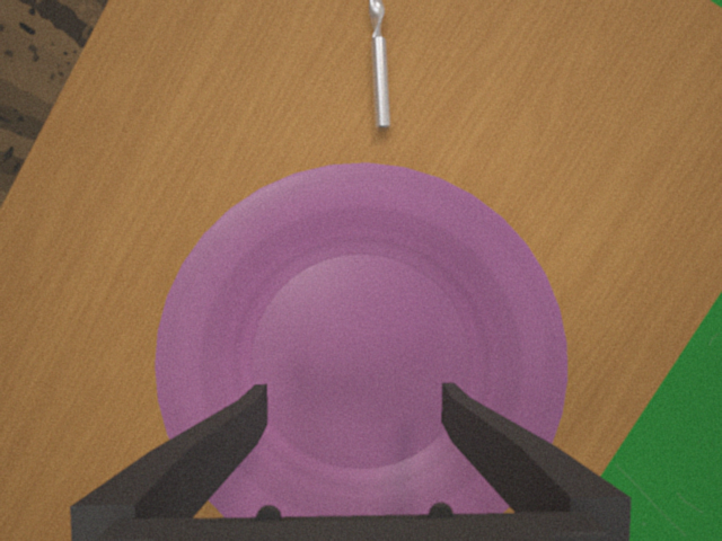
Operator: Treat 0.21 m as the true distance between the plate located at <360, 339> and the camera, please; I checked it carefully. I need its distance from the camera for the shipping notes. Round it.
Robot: 0.21 m
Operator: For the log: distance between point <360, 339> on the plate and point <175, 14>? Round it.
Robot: Around 0.24 m
